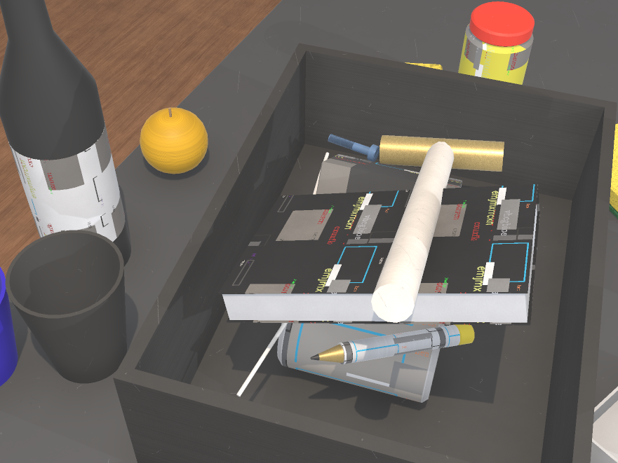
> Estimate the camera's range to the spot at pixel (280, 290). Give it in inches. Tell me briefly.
Along the camera's viewing axis, the spot at pixel (280, 290) is 21.9 inches out.
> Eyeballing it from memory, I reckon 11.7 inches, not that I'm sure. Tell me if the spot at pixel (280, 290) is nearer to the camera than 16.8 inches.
No
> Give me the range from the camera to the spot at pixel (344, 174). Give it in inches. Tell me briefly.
The spot at pixel (344, 174) has a depth from the camera of 27.4 inches.
